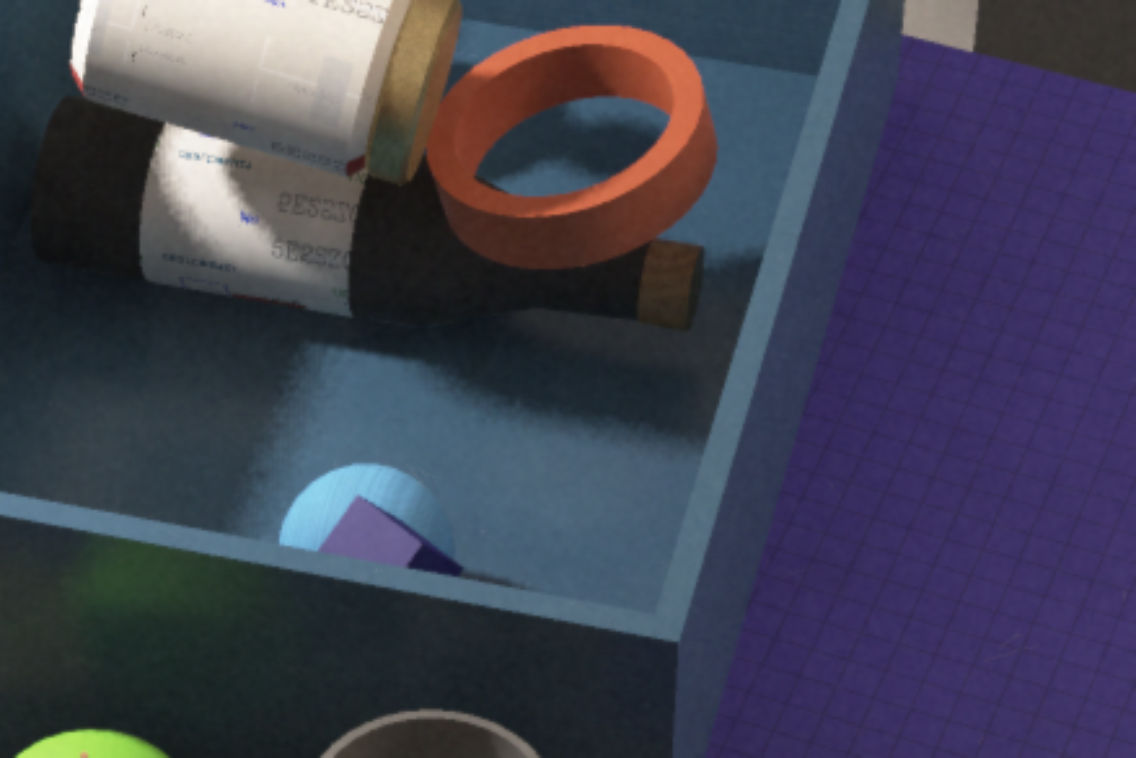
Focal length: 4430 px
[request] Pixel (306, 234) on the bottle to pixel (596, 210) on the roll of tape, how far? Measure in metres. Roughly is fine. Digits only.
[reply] 0.1
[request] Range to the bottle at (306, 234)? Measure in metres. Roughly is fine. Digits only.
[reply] 1.5
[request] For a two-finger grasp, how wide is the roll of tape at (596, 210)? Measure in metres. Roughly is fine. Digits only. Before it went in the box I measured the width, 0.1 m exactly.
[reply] 0.1
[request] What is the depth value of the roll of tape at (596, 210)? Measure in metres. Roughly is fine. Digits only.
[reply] 1.6
